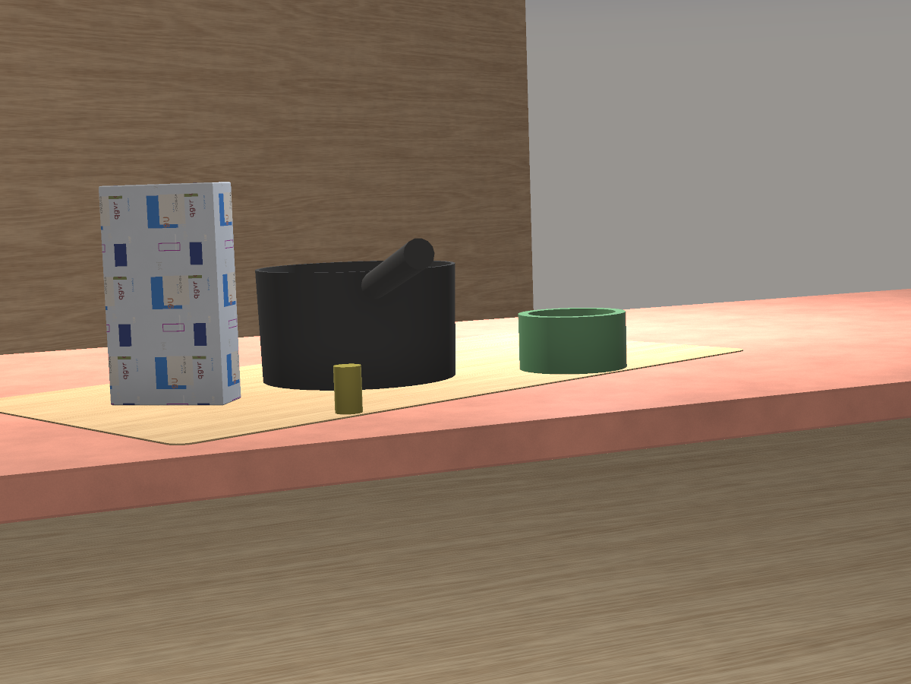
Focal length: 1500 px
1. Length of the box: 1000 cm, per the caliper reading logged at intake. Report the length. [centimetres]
It looks closer to 17 cm, so I'd double-check that 1000 cm.
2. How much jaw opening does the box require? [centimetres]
about 10 cm
